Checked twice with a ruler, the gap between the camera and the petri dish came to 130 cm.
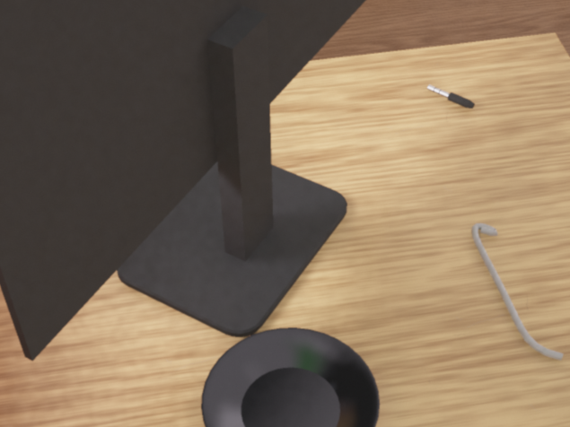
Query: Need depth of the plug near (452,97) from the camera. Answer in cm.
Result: approx. 118 cm
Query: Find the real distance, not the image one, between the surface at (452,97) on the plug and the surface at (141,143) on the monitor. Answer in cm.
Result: approx. 51 cm
